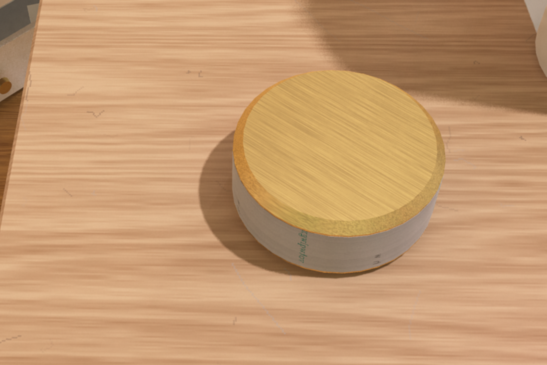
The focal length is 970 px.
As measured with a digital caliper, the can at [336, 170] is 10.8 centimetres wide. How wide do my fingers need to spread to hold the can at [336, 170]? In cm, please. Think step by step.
Actual span = 10.8 cm (as stated)
Answer: 10.8 cm
